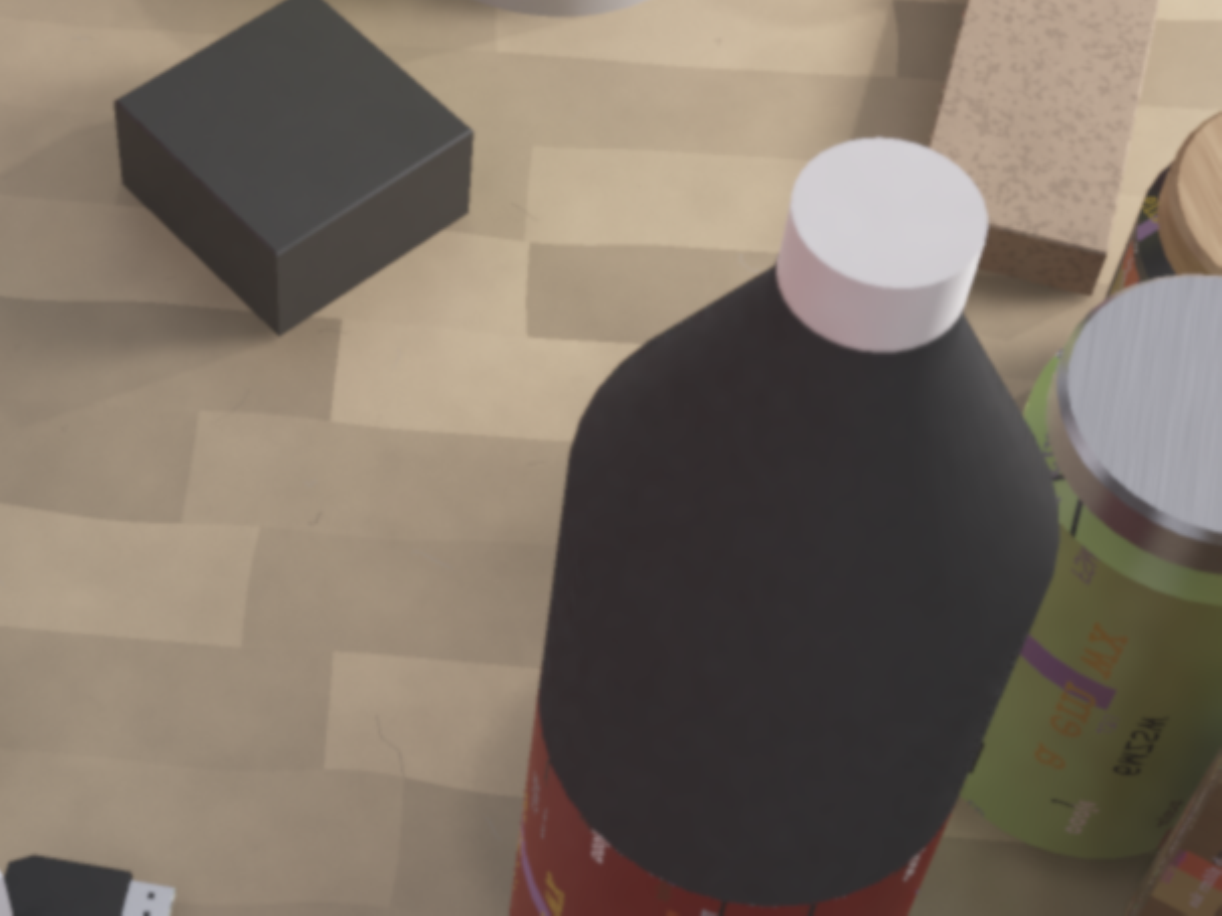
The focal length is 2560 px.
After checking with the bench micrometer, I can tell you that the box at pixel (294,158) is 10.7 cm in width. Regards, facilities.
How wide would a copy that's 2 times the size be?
21.4 cm
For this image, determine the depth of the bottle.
52.1 cm
